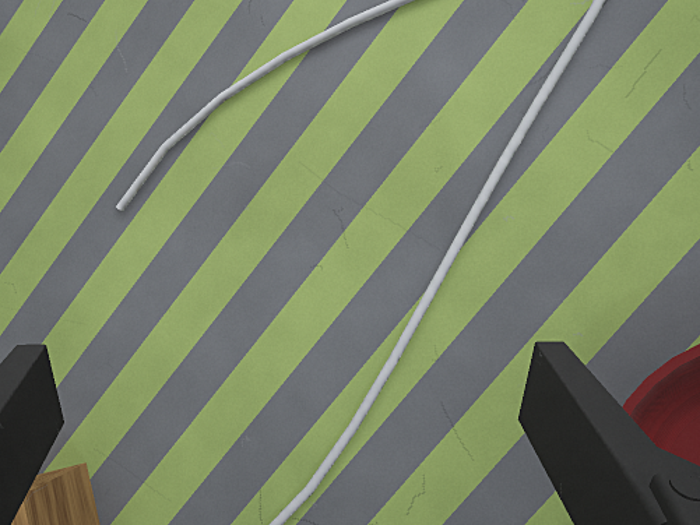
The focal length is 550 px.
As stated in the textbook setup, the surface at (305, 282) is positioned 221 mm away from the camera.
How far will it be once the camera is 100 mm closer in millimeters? 121 mm
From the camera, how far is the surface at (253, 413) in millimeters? 223 mm
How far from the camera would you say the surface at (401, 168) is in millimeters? 216 mm
